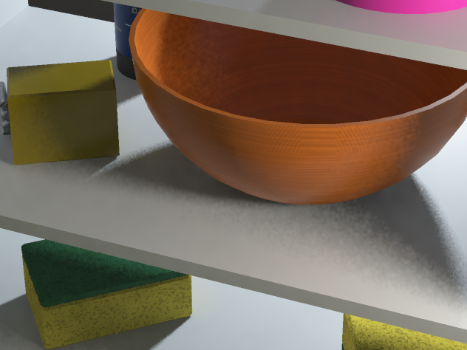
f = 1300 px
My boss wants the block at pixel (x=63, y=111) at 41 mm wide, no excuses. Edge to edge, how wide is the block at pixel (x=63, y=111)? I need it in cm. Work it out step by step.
Distance from the camera ≈ 72.4 cm
Opposite edges: (9, 116), (116, 106)
Apparent span = √((116 − 9)² + (116 − 106)²) = 107 px
True span = distance from the camera × apparent span / focal length = 72.4 × 107 / 1300 = 6.0 cm
